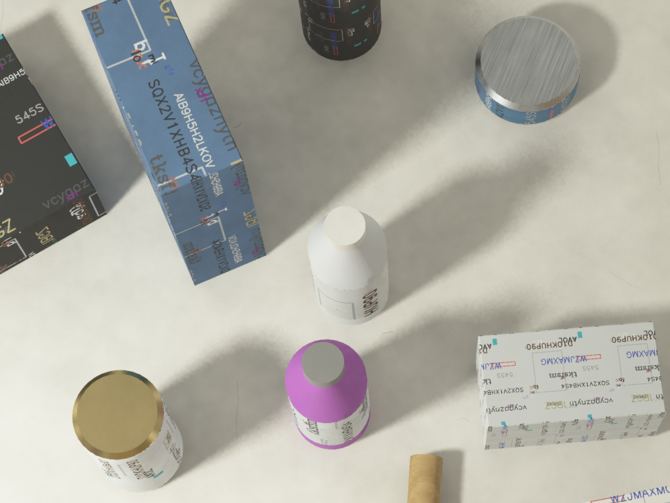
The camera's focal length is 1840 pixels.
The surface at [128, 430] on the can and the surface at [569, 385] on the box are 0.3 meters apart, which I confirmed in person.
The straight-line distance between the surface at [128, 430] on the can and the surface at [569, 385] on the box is 0.3 meters.
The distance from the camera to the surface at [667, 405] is 1.3 meters.
